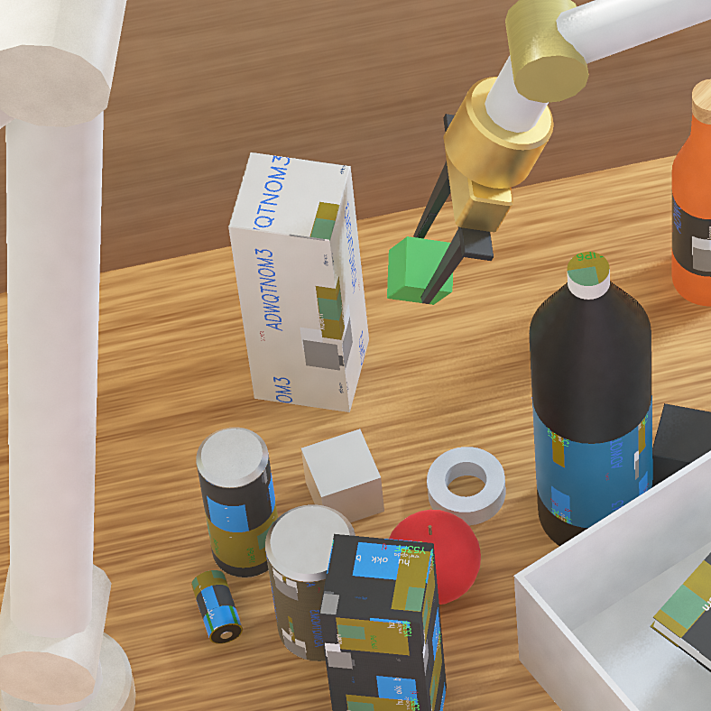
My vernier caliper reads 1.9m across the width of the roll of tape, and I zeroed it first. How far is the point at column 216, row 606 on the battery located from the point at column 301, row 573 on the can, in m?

0.12m

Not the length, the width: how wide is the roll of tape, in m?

Roughly 0.06m. The 1.9m figure must have the wrong number or unit.

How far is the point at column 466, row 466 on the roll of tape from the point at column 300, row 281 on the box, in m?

0.21m

